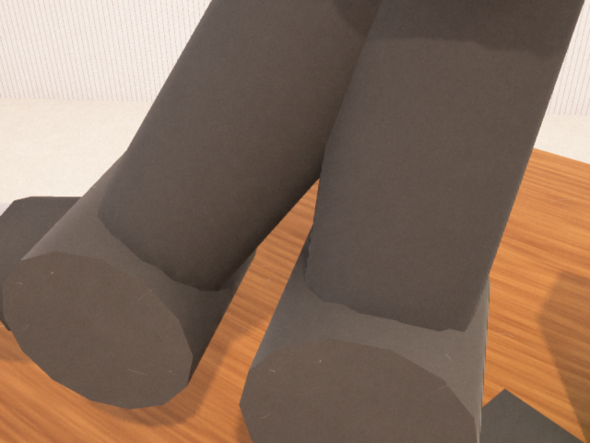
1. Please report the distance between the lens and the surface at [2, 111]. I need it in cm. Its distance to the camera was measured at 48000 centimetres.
48000 centimetres can't be right. It looks like about 275.9 centimetres.
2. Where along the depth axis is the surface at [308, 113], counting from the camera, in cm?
25.3 centimetres
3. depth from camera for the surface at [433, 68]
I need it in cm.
21.9 centimetres
